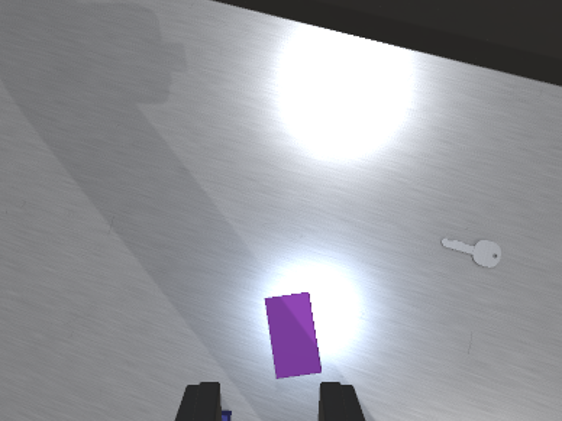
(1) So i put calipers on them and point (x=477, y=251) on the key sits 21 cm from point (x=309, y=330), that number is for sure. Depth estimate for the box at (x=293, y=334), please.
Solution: Roughly 53.1 cm.
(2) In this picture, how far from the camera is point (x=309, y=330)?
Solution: Roughly 53 cm.
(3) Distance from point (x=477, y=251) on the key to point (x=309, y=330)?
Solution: 21 cm.
